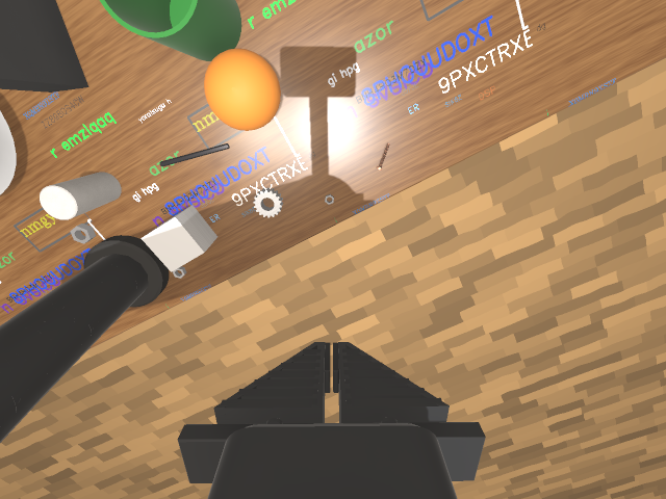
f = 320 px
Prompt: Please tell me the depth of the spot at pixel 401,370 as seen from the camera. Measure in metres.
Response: 1.31 meters.

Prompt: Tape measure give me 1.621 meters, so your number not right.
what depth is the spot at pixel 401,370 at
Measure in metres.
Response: 1.621 meters.

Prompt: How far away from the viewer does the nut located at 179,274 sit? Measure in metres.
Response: 0.49 meters.

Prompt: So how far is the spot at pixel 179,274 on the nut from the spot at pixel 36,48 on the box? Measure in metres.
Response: 0.302 meters.

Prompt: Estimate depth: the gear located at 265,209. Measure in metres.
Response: 0.442 meters.

